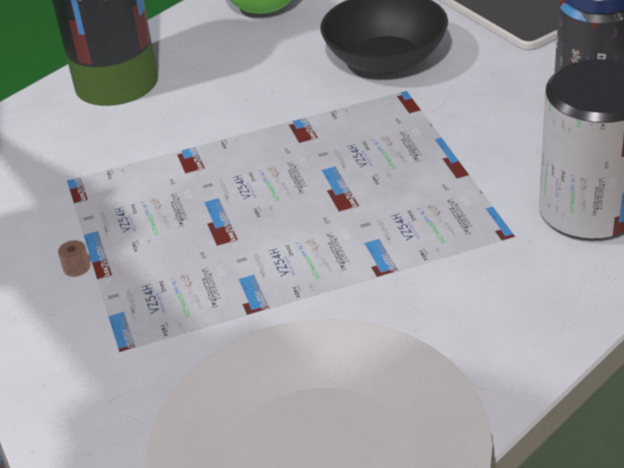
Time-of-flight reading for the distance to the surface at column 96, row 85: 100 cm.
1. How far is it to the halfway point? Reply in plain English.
That comes to 50 cm.
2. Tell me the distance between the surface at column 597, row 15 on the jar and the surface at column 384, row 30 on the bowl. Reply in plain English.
A string stretched from the surface at column 597, row 15 on the jar to the surface at column 384, row 30 on the bowl would measure 20.8 cm.
